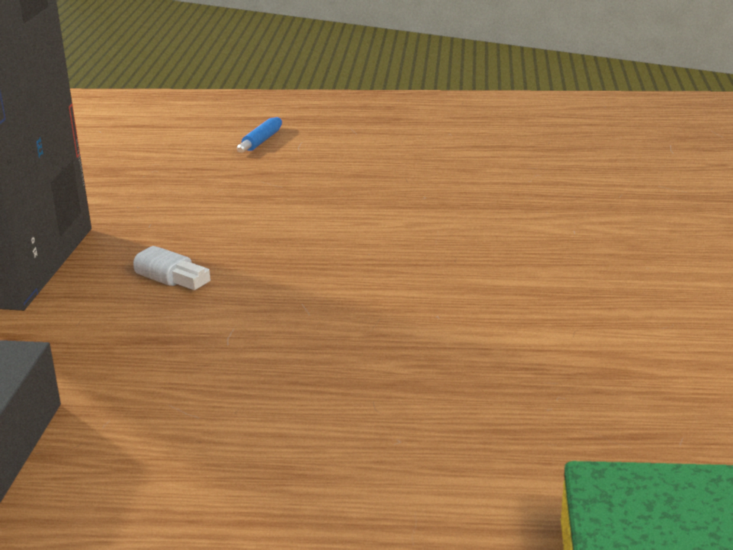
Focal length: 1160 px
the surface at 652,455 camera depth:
455mm
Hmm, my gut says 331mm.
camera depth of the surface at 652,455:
455mm
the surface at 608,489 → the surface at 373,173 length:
348mm
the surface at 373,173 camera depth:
706mm
